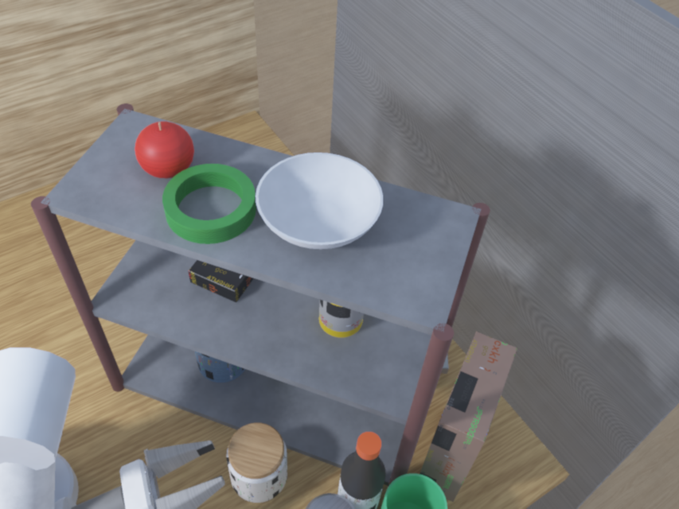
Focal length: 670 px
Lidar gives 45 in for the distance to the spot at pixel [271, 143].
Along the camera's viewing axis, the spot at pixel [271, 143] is 45 in out.
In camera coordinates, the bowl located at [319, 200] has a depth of 24 in.
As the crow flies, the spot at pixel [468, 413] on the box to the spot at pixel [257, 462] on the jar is 9 in.
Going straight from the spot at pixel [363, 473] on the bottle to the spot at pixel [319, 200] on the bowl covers 11 in.
